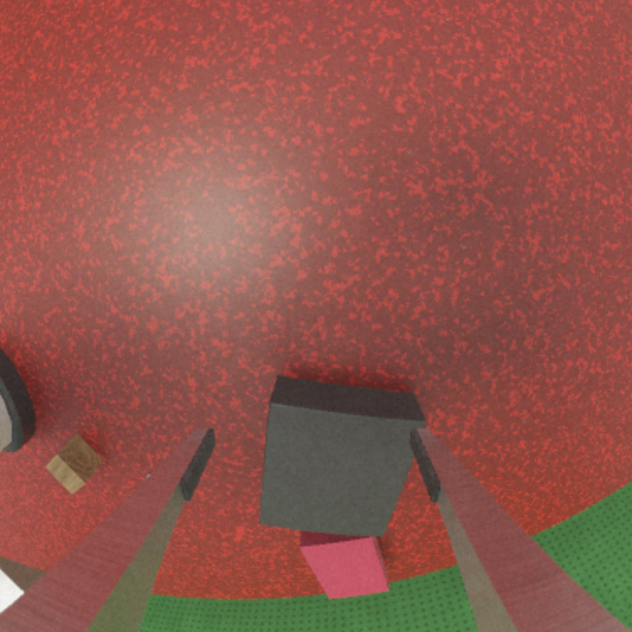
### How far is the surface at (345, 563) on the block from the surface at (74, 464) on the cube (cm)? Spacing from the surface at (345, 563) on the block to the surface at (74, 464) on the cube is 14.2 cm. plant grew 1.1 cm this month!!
14.2 cm

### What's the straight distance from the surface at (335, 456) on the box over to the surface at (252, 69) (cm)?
14.1 cm

